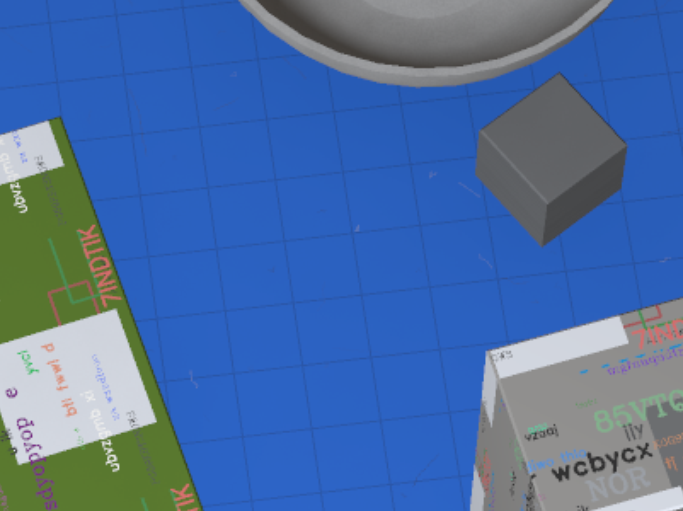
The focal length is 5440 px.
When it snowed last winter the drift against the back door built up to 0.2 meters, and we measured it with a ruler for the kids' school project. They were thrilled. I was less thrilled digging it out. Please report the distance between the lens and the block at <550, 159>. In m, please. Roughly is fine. 1.8 meters
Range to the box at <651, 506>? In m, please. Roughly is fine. 1.6 meters
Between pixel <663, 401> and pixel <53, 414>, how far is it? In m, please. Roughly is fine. 0.2 meters
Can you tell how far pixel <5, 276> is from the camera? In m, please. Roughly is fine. 1.8 meters
